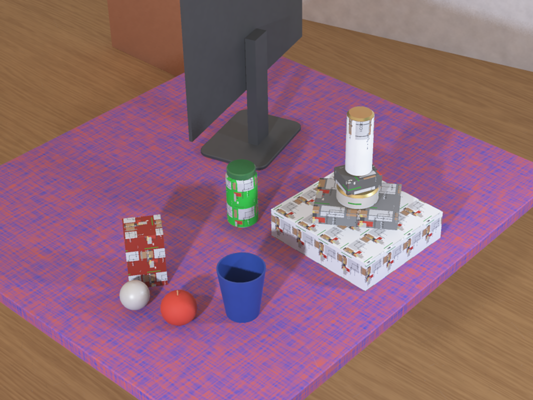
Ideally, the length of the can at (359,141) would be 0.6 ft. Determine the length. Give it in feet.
0.5 ft
